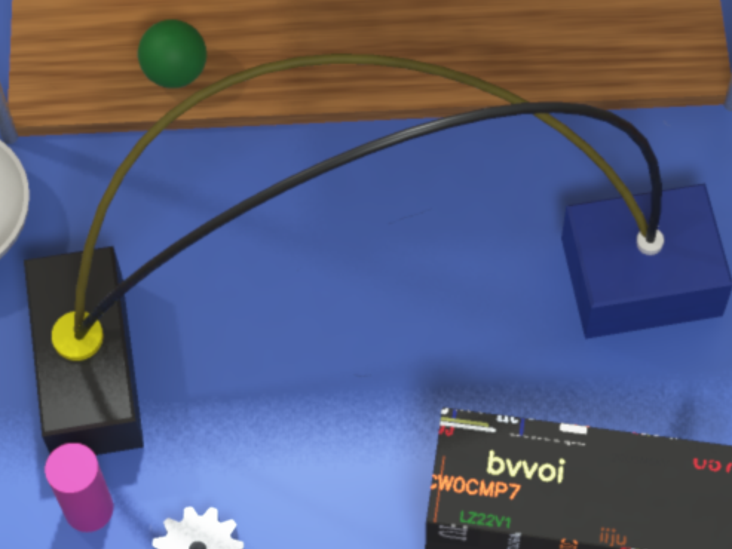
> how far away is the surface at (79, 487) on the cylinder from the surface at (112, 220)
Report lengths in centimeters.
21 centimeters.
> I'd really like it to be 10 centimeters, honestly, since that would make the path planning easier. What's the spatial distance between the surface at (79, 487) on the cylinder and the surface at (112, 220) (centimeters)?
21 centimeters.
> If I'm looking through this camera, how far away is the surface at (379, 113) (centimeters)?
127 centimeters.
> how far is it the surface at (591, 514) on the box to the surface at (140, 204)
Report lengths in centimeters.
36 centimeters.
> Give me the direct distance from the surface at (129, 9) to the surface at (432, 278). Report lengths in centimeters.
27 centimeters.
